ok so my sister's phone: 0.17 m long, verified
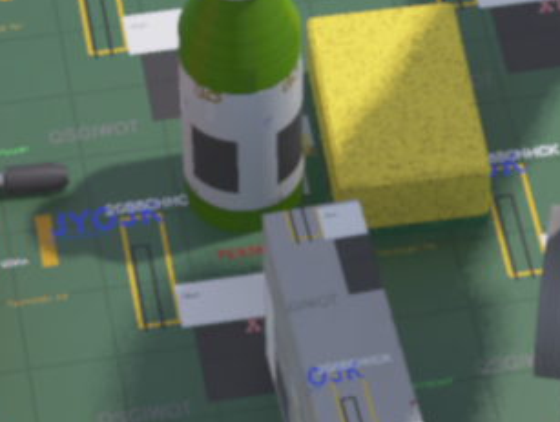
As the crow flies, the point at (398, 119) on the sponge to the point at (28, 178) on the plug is 0.16 m.
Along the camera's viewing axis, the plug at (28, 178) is 1.74 m out.
